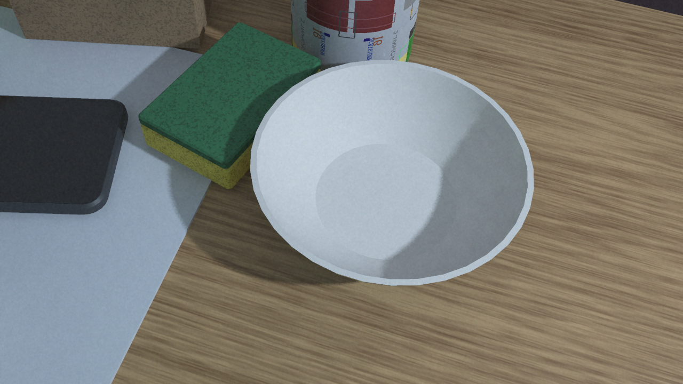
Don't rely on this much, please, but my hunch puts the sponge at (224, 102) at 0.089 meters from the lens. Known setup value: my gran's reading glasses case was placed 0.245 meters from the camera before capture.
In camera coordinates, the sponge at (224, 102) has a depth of 0.367 meters.
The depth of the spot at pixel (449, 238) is 0.347 meters.
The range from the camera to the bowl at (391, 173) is 0.372 meters.
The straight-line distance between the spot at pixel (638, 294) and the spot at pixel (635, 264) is 0.017 meters.
